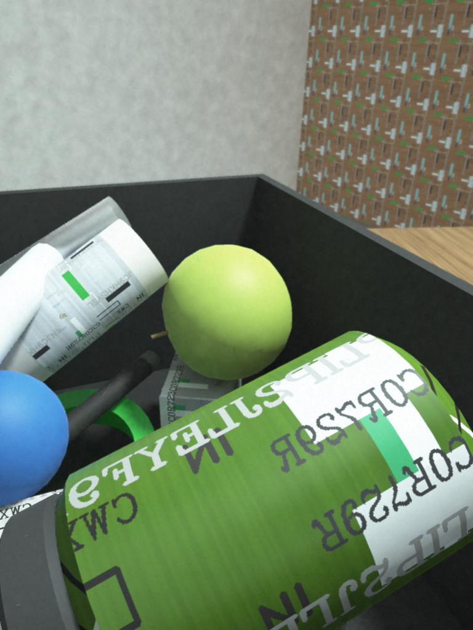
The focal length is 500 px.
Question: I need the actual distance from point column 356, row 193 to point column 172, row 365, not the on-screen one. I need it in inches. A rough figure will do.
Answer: 122

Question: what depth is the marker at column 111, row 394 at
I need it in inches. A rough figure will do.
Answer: 12

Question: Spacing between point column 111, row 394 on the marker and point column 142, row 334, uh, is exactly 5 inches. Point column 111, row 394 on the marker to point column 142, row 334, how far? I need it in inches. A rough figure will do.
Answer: 5

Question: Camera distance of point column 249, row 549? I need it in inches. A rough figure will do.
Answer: 5

